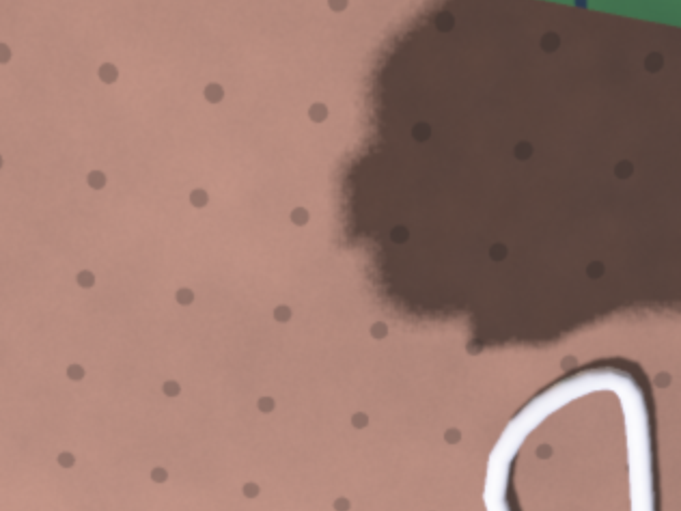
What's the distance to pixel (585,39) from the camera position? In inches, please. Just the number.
6.8
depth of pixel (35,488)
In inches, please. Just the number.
7.3
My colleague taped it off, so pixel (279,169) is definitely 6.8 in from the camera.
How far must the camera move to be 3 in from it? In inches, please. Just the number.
3.8
